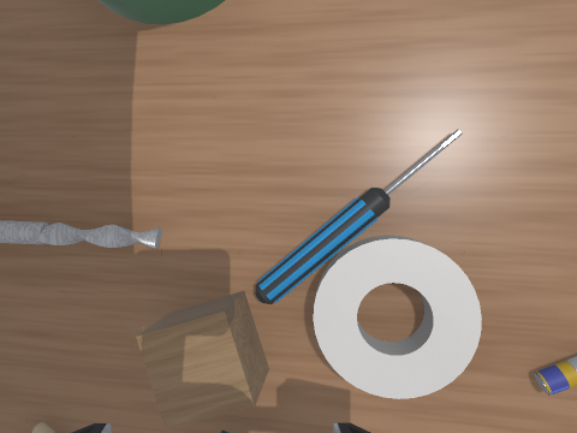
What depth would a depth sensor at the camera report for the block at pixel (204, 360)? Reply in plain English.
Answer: Measured from the camera, the block at pixel (204, 360) is 183 millimeters away.
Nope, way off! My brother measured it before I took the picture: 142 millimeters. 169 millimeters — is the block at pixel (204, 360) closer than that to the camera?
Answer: yes
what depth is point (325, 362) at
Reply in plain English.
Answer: In camera coordinates, point (325, 362) has a depth of 171 millimeters.
